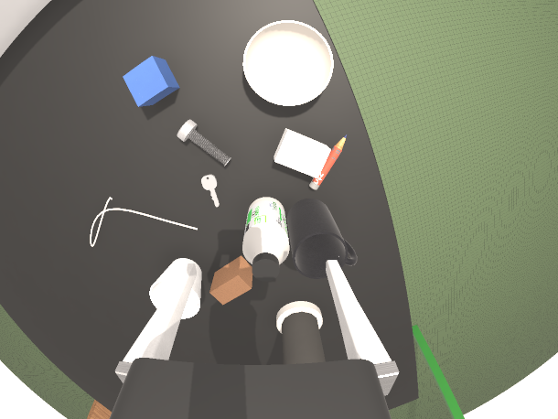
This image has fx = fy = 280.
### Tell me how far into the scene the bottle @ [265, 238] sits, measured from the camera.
Estimated at 0.316 m.

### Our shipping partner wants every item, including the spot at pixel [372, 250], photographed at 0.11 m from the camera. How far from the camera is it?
It's roughly 0.466 m from the lens.

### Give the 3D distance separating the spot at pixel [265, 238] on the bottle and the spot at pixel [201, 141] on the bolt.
Approximately 0.162 m.

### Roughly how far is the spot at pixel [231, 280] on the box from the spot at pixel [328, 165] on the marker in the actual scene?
Straight line: 0.224 m.

